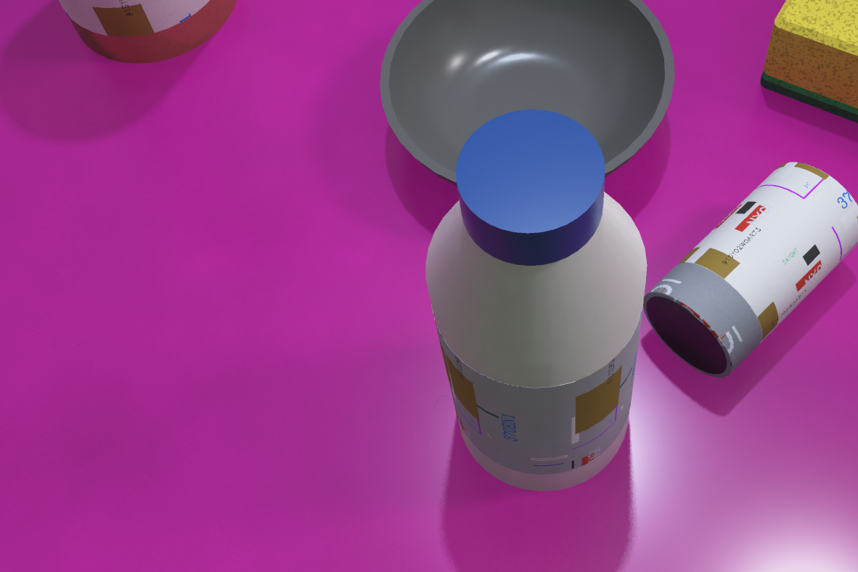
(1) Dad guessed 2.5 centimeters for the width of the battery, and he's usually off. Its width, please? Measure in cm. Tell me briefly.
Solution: Just about 3.2 centimeters.
